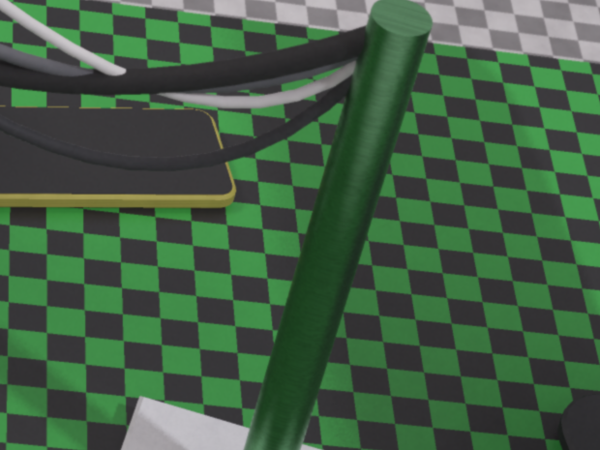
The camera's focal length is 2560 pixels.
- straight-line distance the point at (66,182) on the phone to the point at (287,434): 10 inches.
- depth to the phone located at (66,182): 49 inches.
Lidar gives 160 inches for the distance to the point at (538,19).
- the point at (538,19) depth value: 160 inches.
